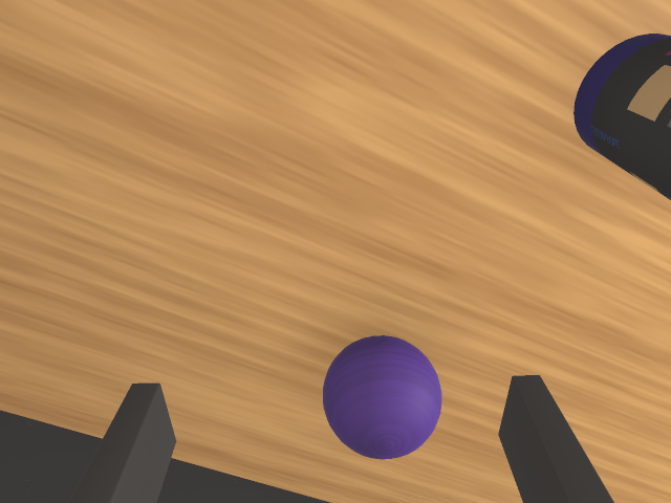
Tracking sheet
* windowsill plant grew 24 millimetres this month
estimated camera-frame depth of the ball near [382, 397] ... 203 millimetres.
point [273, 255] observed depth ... 223 millimetres.
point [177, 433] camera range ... 283 millimetres.
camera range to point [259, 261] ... 225 millimetres.
